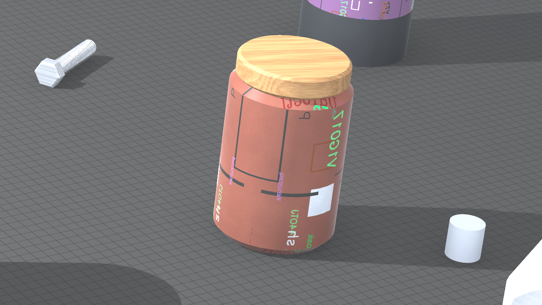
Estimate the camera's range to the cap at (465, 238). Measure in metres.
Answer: 1.65
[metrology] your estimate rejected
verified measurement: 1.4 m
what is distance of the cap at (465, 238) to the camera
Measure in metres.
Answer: 1.4
